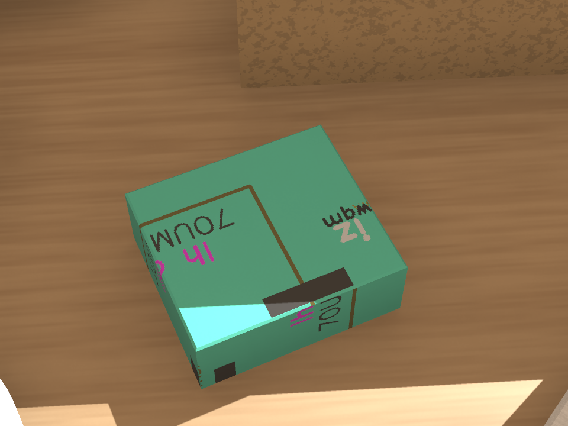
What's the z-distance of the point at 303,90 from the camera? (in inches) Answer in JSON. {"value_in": 17}
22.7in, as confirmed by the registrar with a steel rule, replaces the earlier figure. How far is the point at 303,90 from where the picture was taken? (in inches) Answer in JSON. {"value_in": 22.7}
